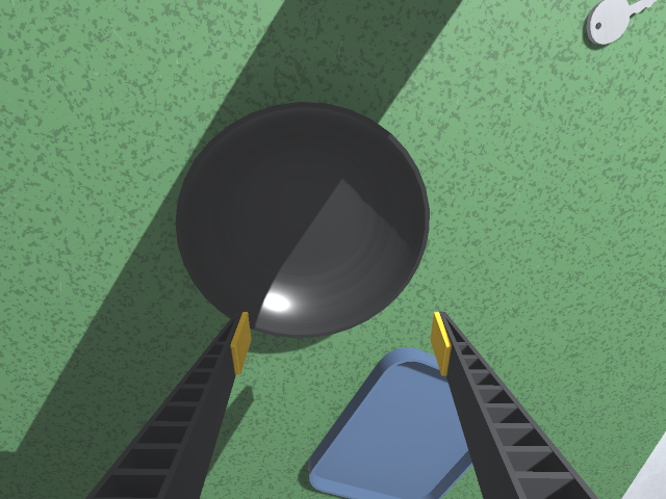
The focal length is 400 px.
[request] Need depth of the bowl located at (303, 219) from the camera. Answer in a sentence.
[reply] The depth is 0.281 m.
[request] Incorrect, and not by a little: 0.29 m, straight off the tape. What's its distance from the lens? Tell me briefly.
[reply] Based on your figure, 0.29 m.
